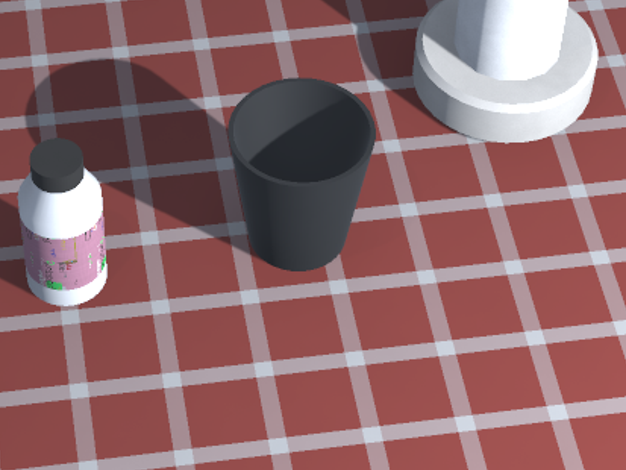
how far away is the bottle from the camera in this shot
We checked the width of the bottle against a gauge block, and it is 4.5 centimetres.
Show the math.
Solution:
True size = 4.5 cm (your figure)
Endpoints: (21, 225), (101, 219)
Apparent size = √((101 - 21)² + (225 - 219)²) = 80 px
Focal length ≈ 2030 px
Distance = focal length · true size / apparent size = 2030 · 4.5 / 80 = 114.2 cm
